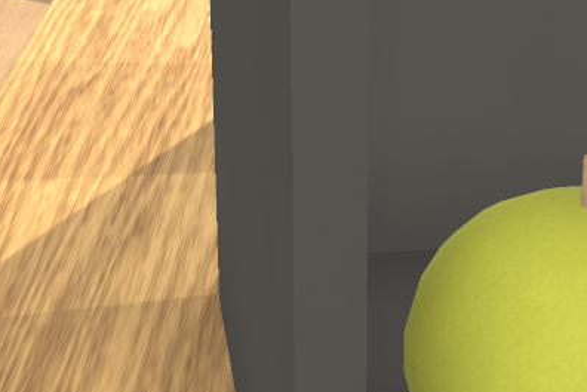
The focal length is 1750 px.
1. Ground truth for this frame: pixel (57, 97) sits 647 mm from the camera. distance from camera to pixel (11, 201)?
Roughly 555 mm.
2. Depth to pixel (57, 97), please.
647 mm.
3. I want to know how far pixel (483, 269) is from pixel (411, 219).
Roughly 148 mm.
